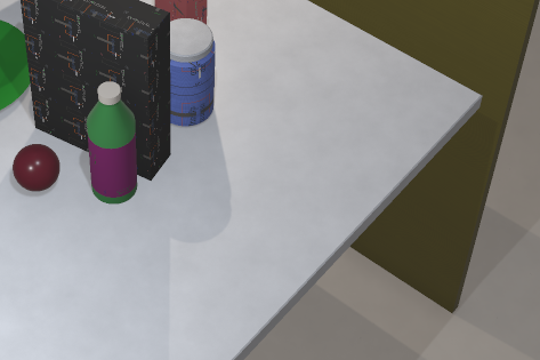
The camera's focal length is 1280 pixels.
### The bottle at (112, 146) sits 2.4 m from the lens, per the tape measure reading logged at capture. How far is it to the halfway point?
1.2 m

